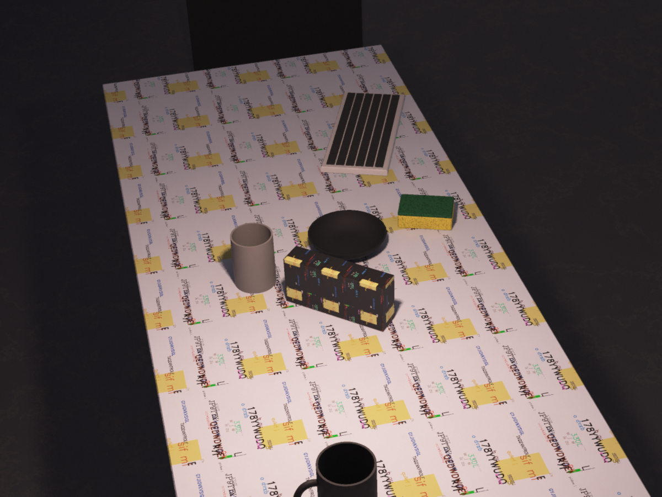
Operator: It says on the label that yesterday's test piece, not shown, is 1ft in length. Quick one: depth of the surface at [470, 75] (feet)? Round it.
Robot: 14ft
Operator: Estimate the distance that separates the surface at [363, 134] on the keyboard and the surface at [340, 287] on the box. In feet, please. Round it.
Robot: 2ft
